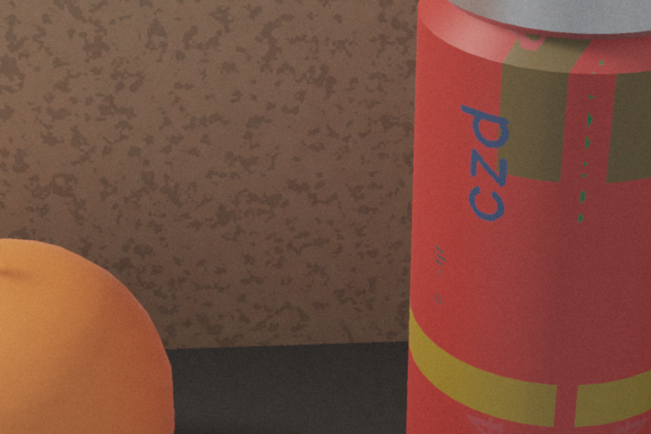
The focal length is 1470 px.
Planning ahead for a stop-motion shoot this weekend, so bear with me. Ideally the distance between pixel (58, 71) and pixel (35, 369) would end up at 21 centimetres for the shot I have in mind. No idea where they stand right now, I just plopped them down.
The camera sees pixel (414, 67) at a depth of 38.9 centimetres.
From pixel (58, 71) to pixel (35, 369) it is 10.5 centimetres.
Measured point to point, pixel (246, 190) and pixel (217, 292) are 3.4 centimetres apart.
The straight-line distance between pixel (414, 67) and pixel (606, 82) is 11.8 centimetres.
